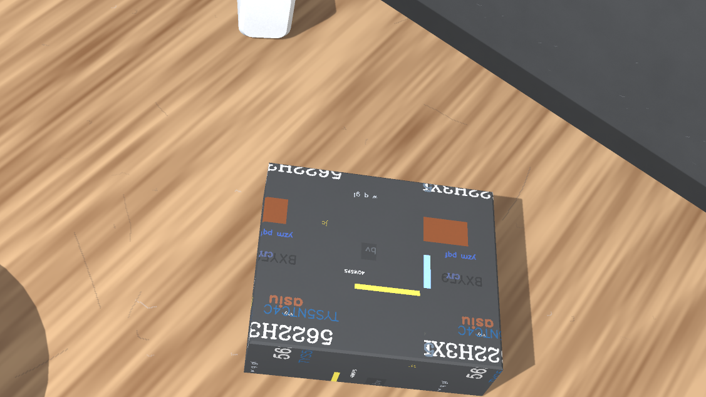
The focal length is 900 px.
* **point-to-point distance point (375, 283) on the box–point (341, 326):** 0.022 meters.
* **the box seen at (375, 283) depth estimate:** 0.319 meters.
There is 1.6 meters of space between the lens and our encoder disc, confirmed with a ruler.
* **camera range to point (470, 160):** 0.391 meters.
